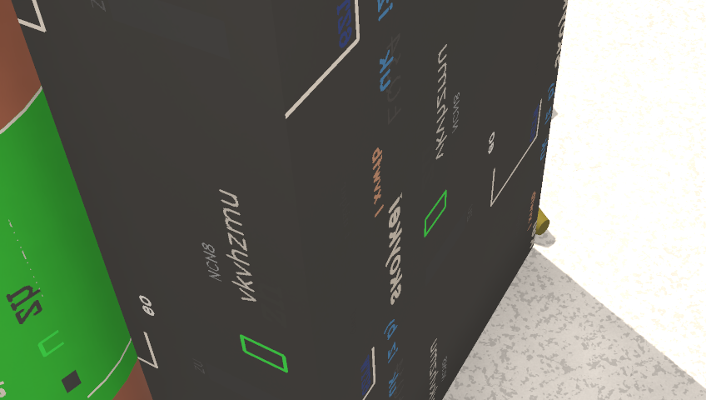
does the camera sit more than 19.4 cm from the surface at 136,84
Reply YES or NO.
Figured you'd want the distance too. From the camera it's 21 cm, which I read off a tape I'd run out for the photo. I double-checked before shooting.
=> YES.
